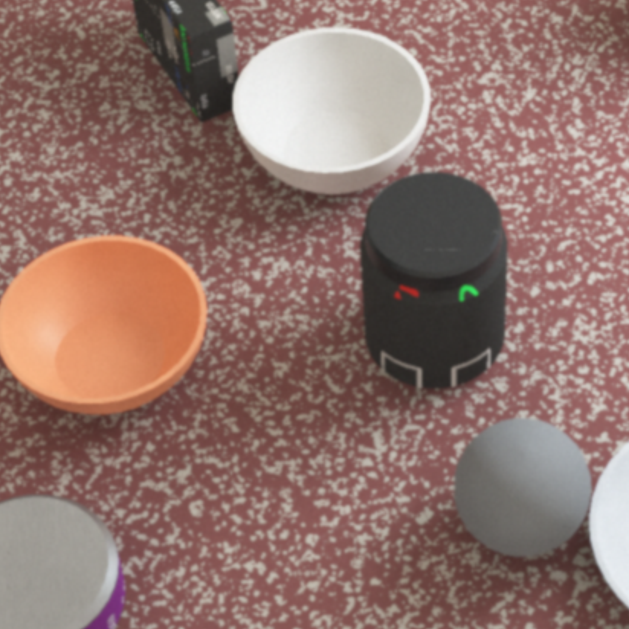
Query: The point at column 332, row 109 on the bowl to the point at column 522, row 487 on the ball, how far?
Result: roughly 31.6 centimetres
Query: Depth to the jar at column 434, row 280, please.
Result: roughly 103 centimetres
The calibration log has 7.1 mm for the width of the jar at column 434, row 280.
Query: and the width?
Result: It looks closer to 7.1 centimetres, so I'd double-check that 7.1 mm.
